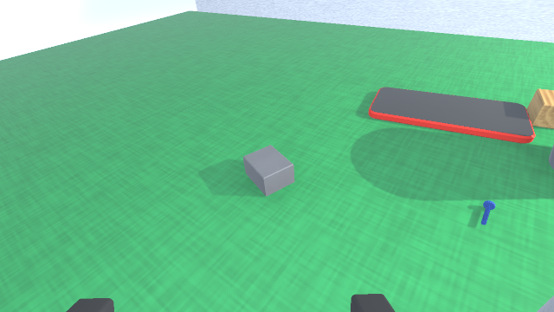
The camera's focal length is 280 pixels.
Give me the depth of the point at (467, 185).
Approx. 22.8cm.
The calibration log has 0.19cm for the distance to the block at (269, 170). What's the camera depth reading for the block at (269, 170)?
Roughly 22.9cm. The 0.19cm figure must have the wrong number or unit.
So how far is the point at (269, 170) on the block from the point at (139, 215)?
Approx. 11.1cm.
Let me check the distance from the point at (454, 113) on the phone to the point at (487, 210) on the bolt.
Approx. 13.5cm.
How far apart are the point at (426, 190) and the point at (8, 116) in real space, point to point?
Approx. 53.2cm.
